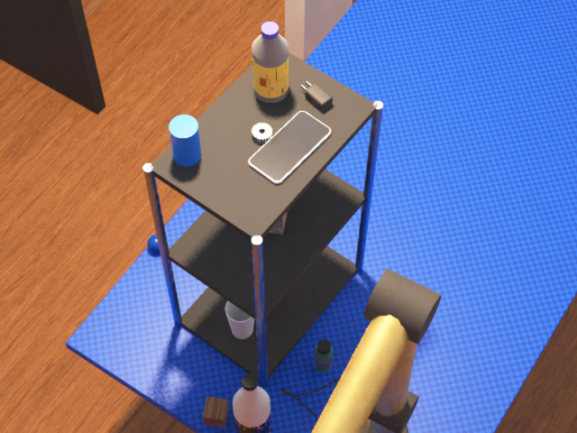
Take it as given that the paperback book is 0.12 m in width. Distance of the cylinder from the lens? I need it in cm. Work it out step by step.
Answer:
Real span ≈ 4.7 cm
Edges: (171, 142), (198, 138)
Span in pixels = sqrt((198 - 171)^2 + (142 - 138)^2) = 27 px
Focal length ≈ 1070 px
Distance = focal length * real span / span in pixels = 1070 * 4.7 / 27 = 186.3 cm
